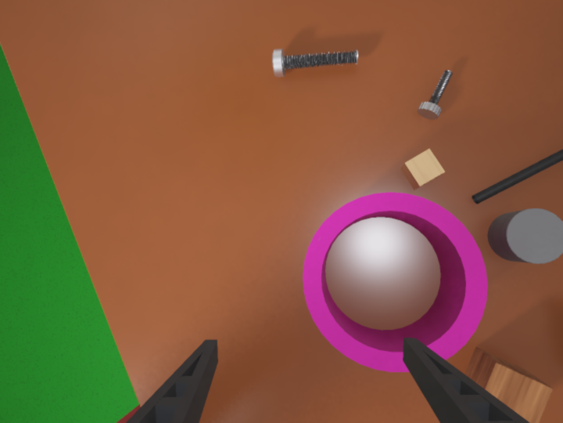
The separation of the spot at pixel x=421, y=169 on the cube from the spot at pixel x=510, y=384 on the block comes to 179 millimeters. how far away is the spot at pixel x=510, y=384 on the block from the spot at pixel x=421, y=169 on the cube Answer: Based on your figure, 179 millimeters.
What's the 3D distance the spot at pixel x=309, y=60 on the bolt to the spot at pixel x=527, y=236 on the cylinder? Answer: Straight line: 244 millimeters.
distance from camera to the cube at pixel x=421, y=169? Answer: The depth is 302 millimeters.
